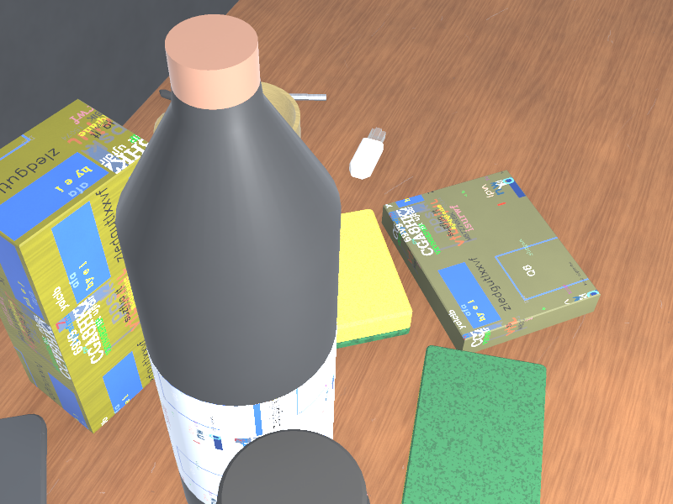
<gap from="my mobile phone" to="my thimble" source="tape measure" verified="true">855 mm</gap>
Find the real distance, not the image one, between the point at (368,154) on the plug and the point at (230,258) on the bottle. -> 388 mm
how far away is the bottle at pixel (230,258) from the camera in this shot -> 306 mm
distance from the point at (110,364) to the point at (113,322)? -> 34 mm
